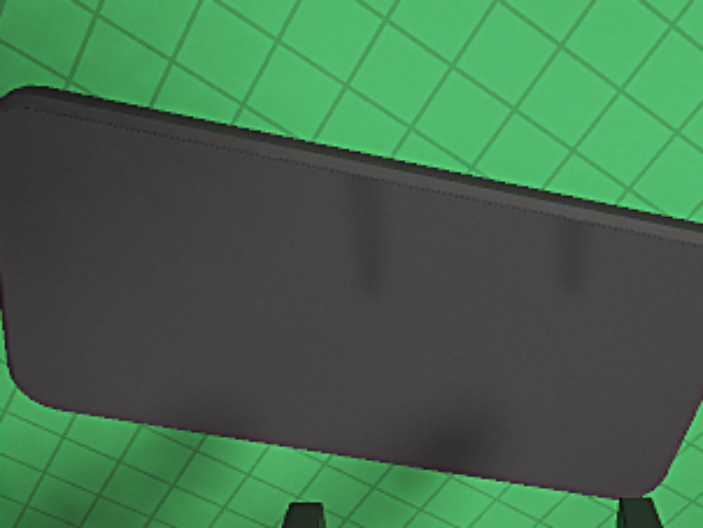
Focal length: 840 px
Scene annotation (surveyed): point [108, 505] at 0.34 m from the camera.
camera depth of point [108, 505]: 0.34 m
